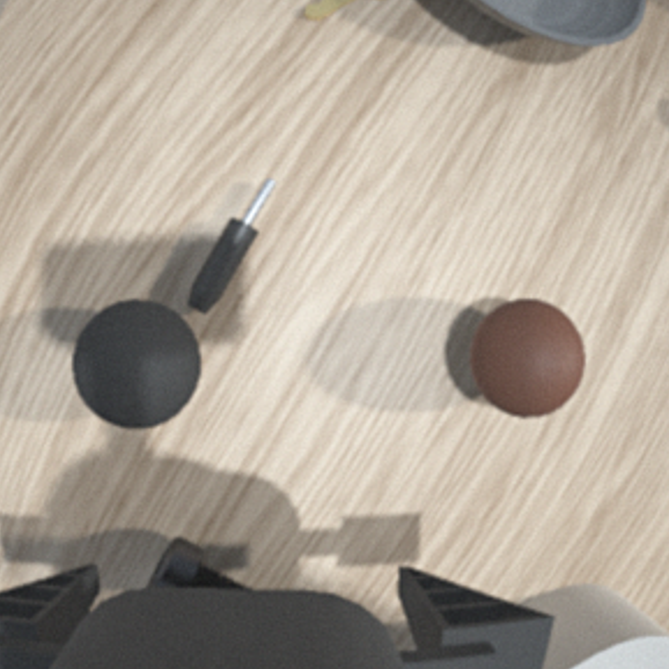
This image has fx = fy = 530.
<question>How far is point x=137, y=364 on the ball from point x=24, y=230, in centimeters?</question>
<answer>7.9 centimeters</answer>
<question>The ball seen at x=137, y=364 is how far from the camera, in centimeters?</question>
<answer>13.3 centimeters</answer>
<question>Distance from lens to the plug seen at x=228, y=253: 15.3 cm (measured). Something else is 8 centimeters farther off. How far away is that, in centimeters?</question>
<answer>23.3 centimeters</answer>
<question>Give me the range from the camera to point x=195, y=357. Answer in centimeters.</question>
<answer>13.9 centimeters</answer>
